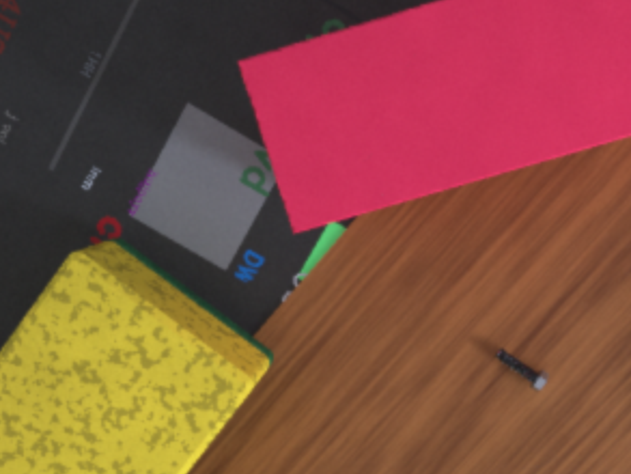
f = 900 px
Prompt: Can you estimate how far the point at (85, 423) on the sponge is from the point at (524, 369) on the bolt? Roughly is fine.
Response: 13 centimetres.

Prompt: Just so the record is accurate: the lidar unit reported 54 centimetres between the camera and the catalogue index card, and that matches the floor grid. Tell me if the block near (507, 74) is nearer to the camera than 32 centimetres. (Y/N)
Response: Y.

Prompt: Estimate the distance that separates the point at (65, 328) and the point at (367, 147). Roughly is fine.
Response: 11 centimetres.

